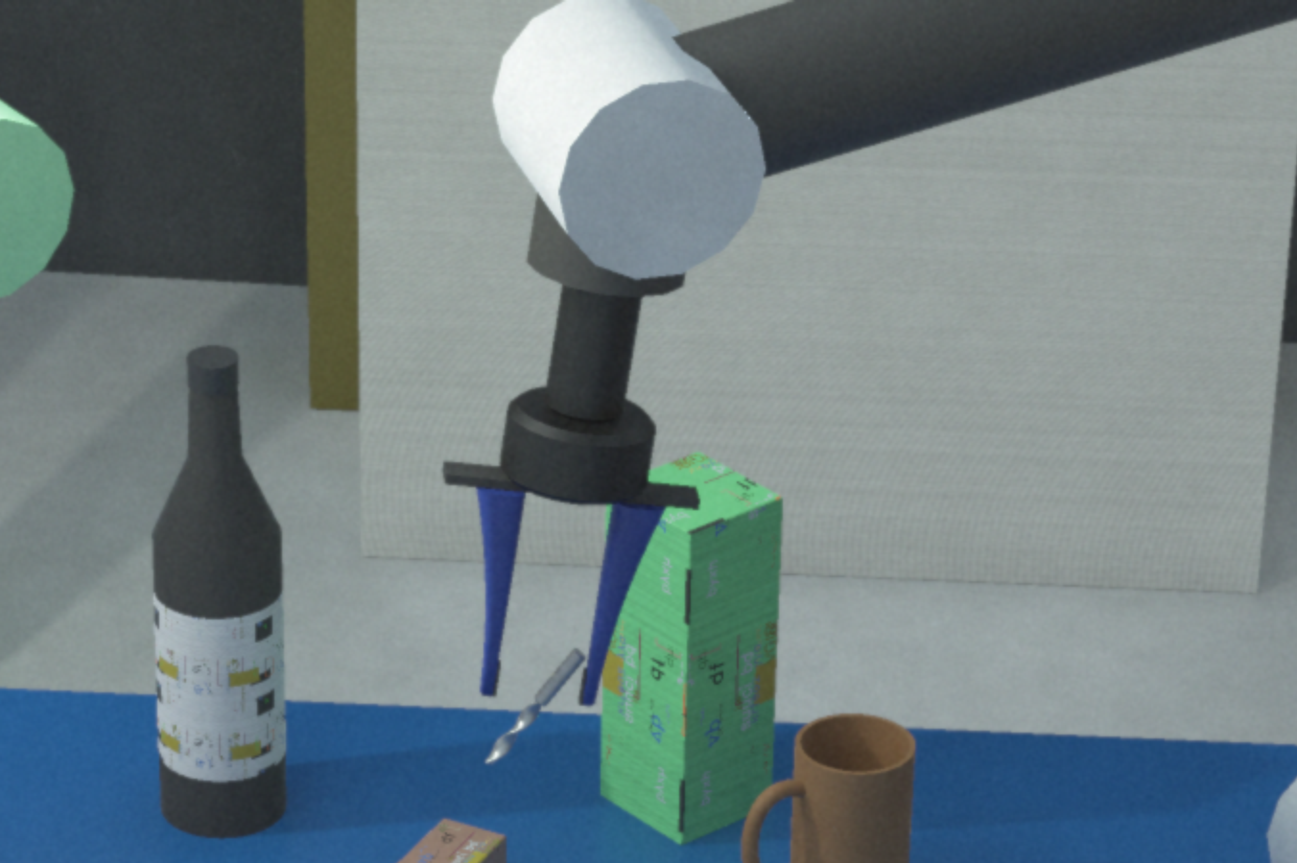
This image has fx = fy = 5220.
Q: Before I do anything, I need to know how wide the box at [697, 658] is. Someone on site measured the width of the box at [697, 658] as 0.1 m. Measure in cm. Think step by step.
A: True span = 10.0 cm (from the question)
So the width is 10.0 cm.
